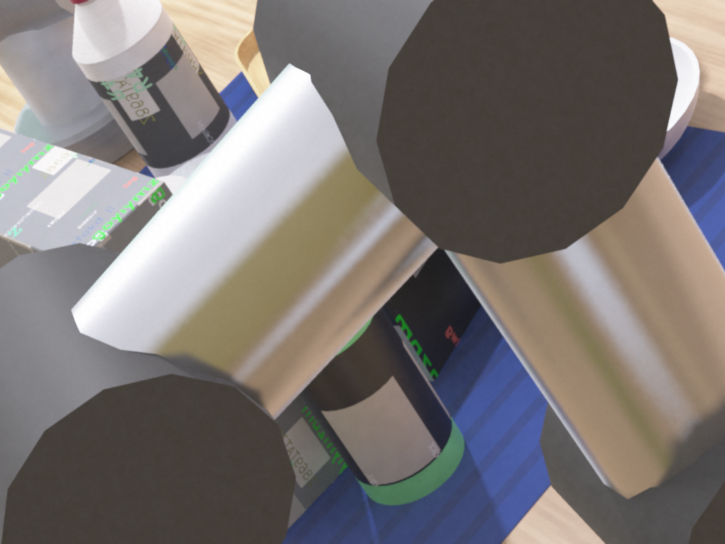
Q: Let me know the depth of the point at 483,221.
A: 69.6 centimeters
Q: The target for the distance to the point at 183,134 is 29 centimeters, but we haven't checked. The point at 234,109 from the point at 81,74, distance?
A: 11.2 centimeters
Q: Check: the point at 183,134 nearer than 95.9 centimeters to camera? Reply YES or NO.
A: NO
